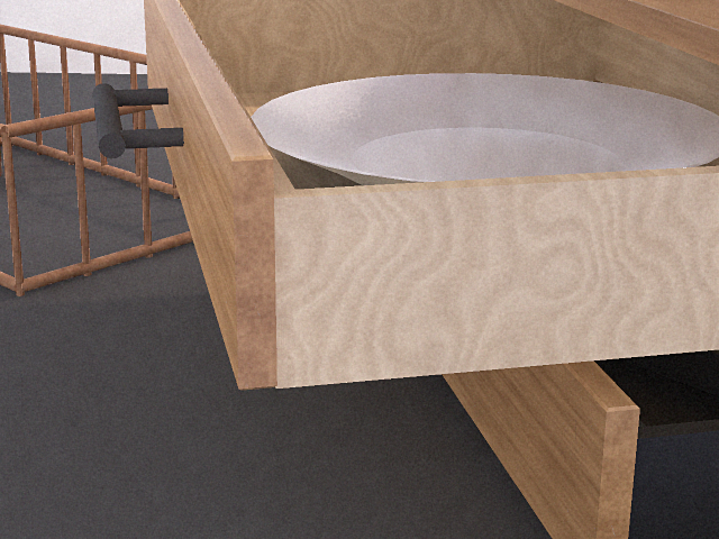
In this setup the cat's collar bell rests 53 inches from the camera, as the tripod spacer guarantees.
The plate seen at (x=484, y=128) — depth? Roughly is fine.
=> About 27 inches.
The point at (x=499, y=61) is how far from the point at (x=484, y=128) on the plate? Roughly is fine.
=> About 6 inches.
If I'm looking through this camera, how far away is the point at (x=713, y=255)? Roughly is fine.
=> About 16 inches.
